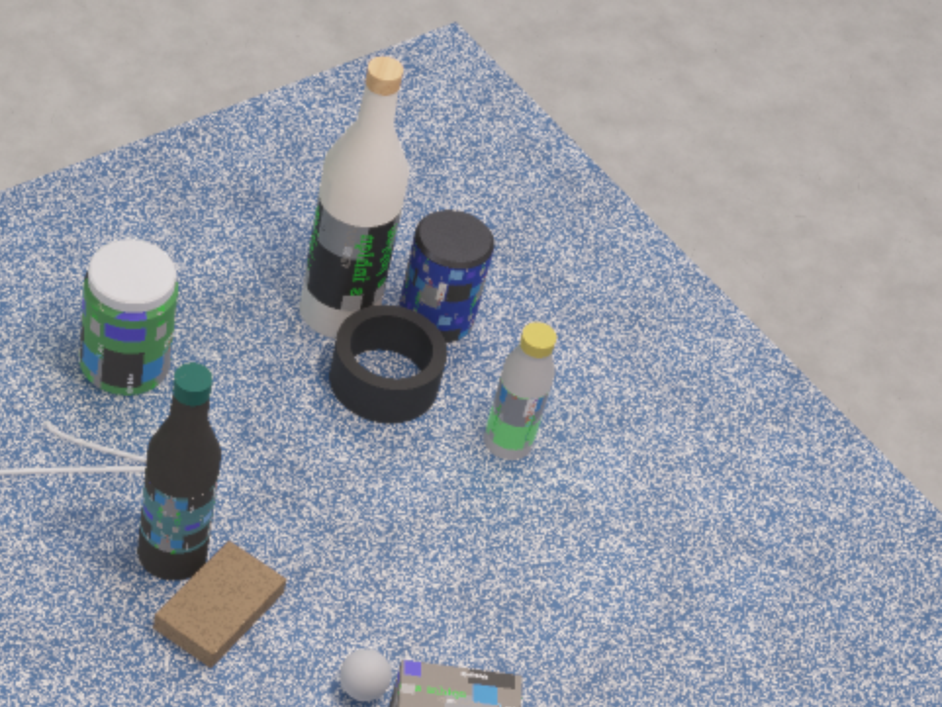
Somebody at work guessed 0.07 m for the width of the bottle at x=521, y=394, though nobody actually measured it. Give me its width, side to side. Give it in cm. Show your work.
Depth ≈ 195.6 cm
Edge pixels: (498, 383), (546, 398)
Apparent size = sqrt((546 - 498)^2 + (398 - 383)^2) = 50 px
Focal length ≈ 2230 px
True size = depth * apparent size / focal length = 195.6 * 50 / 2230 = 4.4 cm
